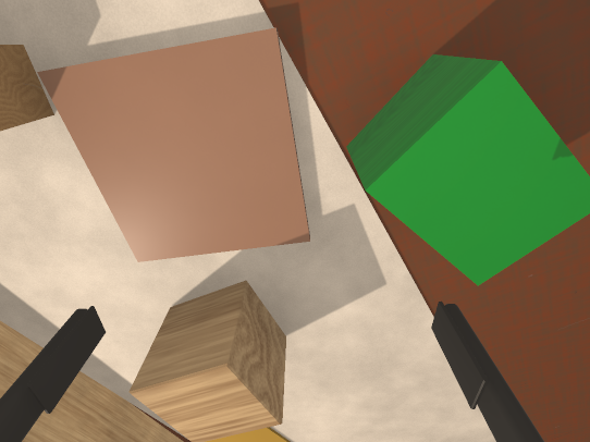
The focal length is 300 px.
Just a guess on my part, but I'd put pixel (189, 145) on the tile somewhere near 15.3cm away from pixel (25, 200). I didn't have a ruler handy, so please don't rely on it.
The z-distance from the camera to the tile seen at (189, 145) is 14.9cm.
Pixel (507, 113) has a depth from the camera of 9.6cm.
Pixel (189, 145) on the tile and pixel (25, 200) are 11cm apart.
